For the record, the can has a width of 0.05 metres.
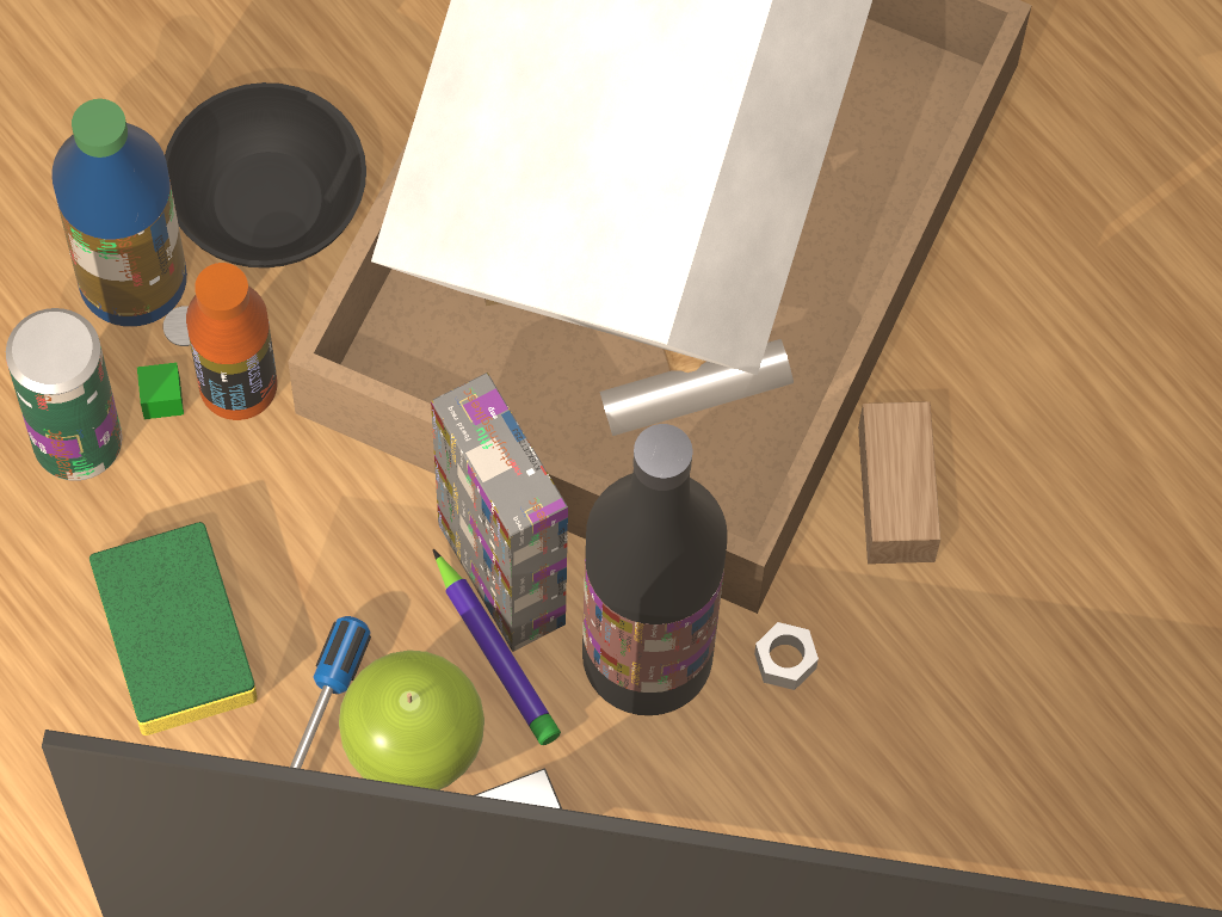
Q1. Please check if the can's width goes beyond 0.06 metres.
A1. no

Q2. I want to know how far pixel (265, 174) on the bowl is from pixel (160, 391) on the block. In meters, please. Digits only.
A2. 0.16

